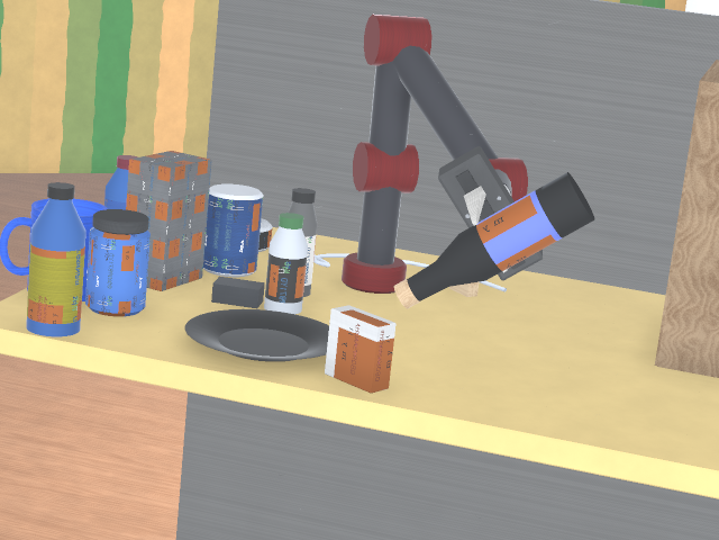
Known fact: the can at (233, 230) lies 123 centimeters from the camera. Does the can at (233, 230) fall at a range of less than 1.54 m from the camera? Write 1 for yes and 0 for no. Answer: 1
